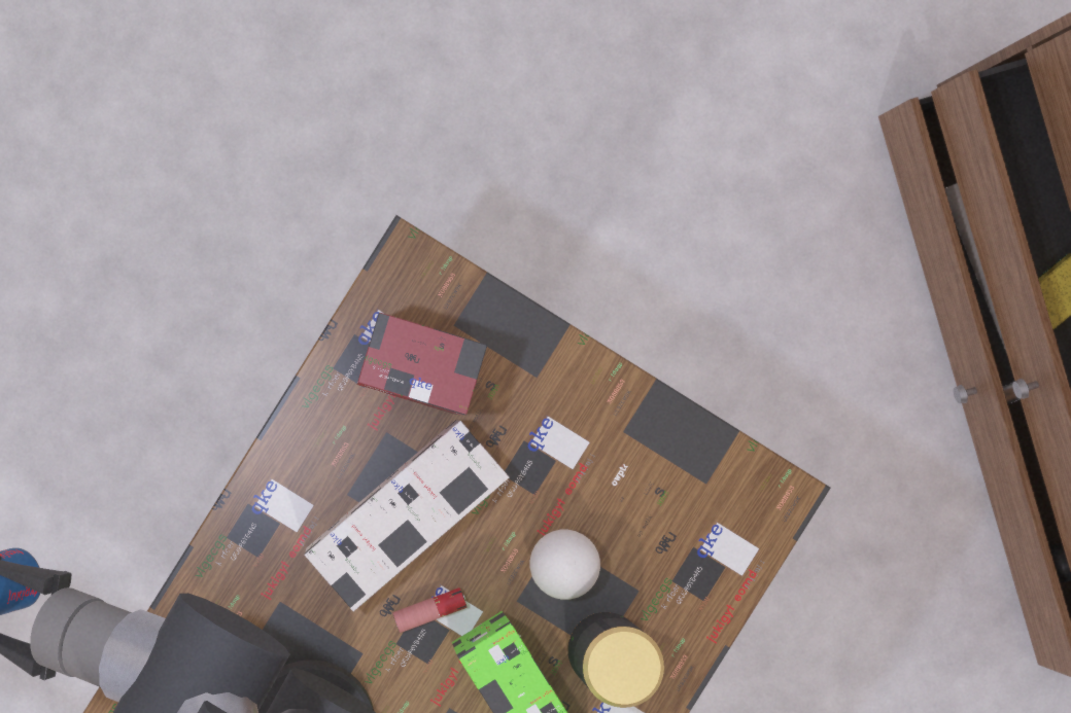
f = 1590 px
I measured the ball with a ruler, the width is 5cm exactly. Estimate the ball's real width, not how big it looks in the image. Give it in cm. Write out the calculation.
Actual size = 5.0 cm (from the question)
There's nothing to calculate: the width is 5.0 cm.
